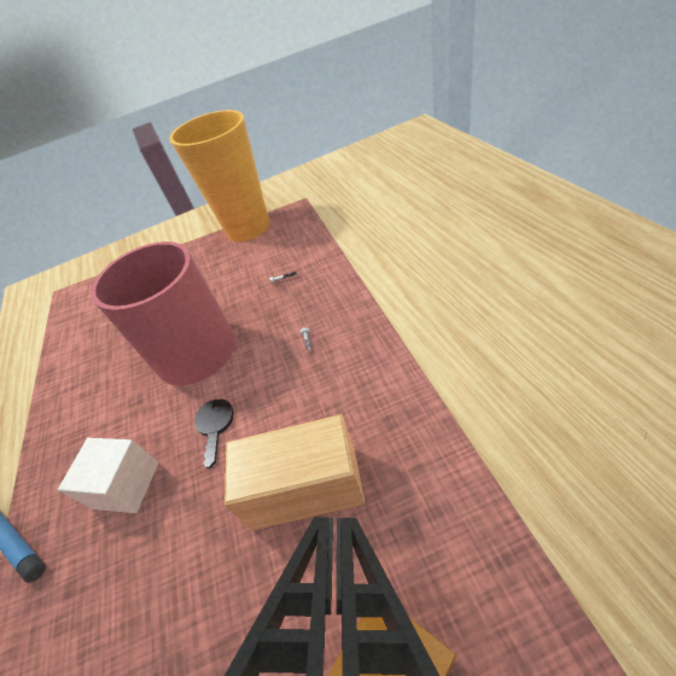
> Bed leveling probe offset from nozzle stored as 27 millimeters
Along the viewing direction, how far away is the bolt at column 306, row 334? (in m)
0.304 m
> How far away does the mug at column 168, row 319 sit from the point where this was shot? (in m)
0.257 m
